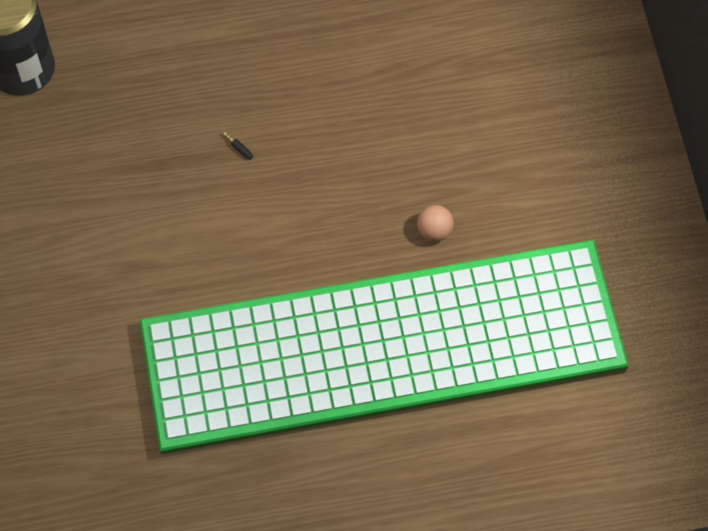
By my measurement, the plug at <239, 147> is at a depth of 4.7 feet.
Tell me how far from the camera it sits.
You said it's 4.7 feet.
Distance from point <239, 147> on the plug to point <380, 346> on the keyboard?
It comes to 0.7 feet.
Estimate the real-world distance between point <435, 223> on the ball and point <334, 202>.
It comes to 0.3 feet.
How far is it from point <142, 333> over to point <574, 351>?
1.1 feet
